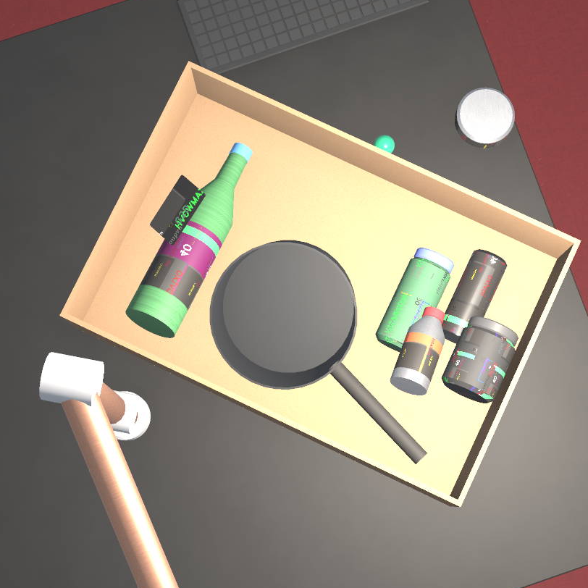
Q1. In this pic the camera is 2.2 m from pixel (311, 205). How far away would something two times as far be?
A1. 4.4 m

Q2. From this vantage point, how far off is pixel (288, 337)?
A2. 2.14 m

